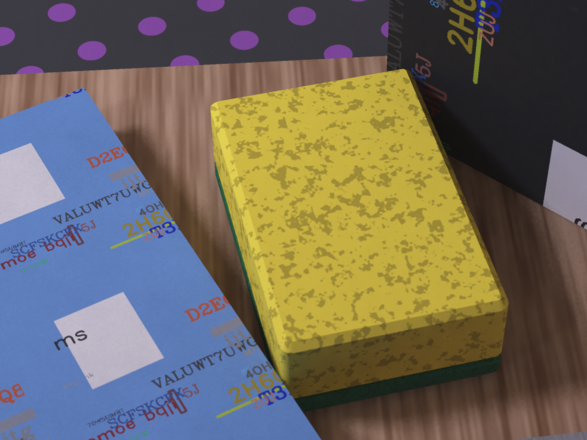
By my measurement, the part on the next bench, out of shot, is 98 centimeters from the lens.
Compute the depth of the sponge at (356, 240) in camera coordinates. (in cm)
40.7
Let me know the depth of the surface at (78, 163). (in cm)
44.5
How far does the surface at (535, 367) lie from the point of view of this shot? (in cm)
41.5
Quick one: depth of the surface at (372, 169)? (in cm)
42.3
